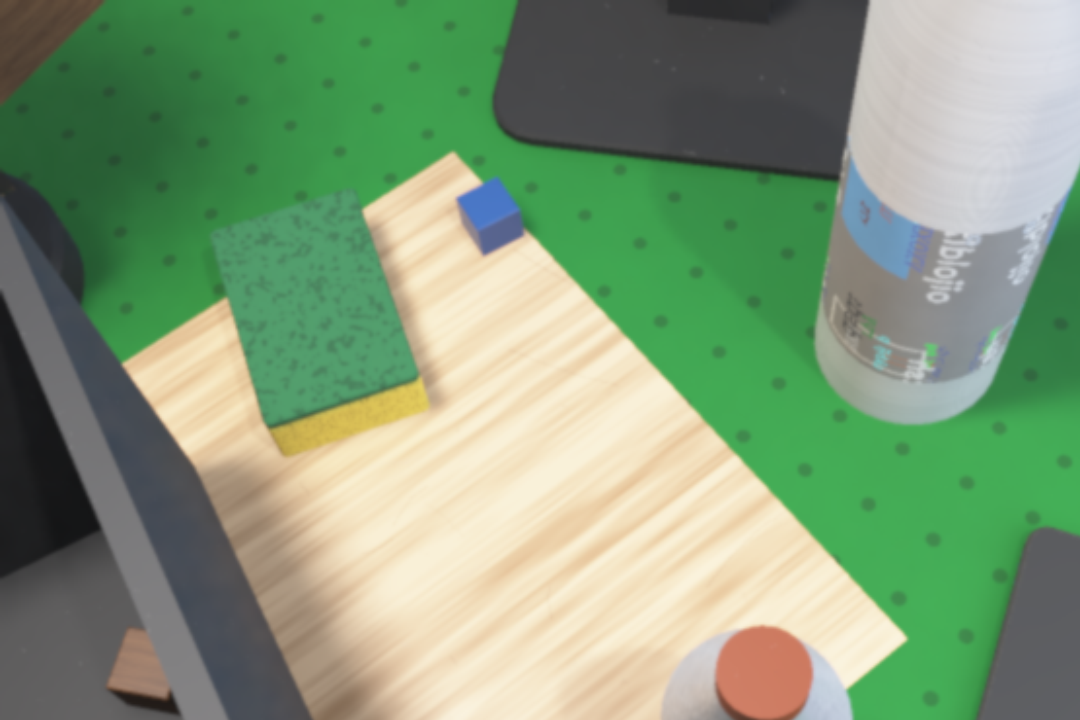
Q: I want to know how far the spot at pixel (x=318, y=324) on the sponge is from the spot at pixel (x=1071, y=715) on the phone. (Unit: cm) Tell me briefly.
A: ~37.6 cm
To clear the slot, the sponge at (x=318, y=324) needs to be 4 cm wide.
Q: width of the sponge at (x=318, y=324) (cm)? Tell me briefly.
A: roughly 7.2 cm
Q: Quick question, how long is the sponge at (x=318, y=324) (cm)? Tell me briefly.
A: Roughly 11.7 cm.
